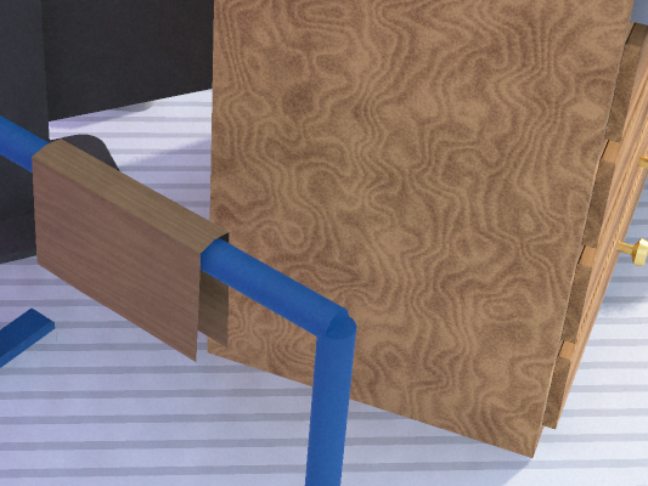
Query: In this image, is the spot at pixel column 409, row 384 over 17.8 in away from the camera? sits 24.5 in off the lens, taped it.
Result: yes
